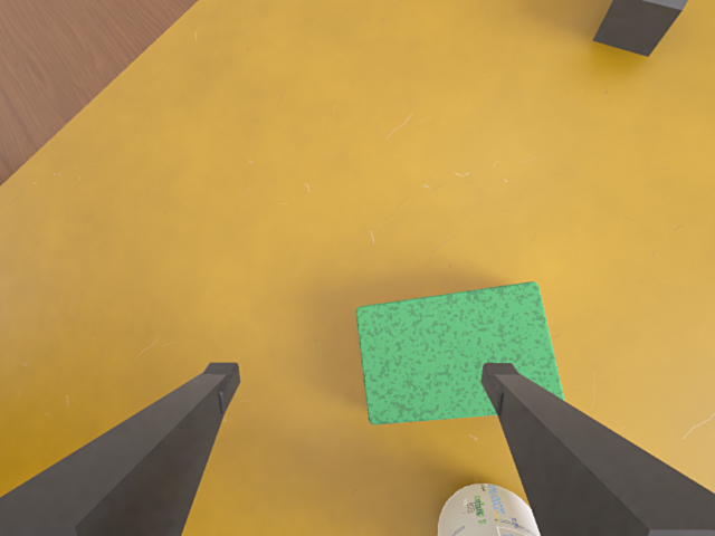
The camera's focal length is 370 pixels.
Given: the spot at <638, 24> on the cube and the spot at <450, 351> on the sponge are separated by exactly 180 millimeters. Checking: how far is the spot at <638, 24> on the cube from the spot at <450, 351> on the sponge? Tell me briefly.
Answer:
Straight line: 180 millimeters.
